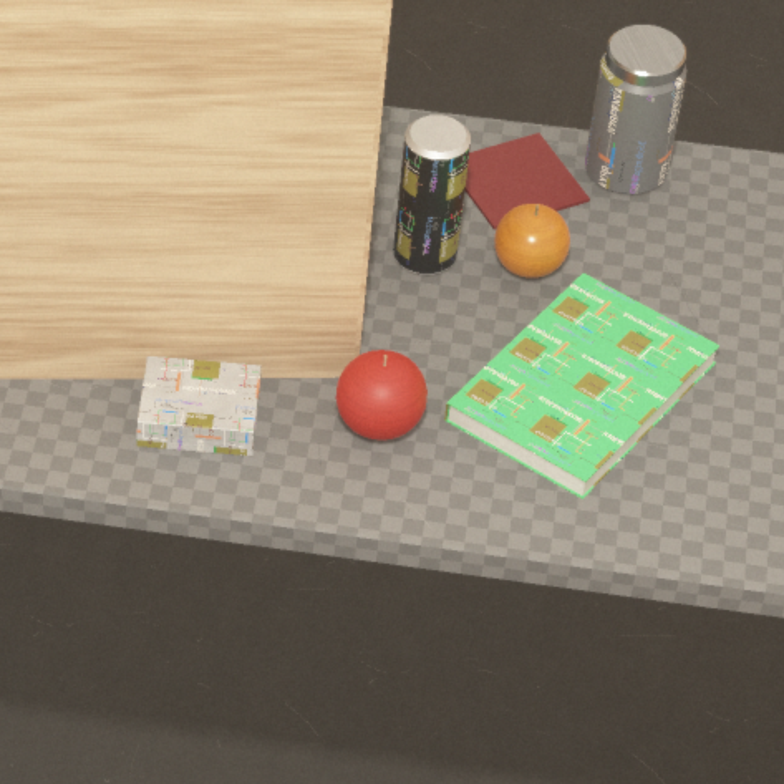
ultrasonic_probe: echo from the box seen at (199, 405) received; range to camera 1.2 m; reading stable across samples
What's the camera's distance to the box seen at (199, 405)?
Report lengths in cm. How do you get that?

Distance = 120.0 cm (as stated)
Answer: 120.0 cm
